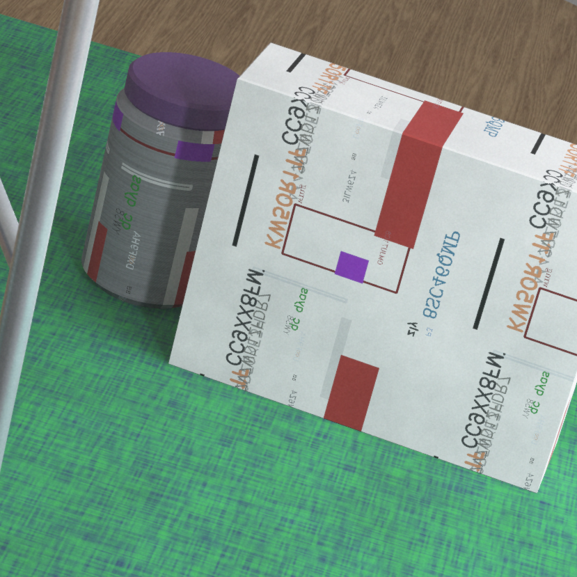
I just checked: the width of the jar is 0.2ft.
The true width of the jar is 0.2ft.
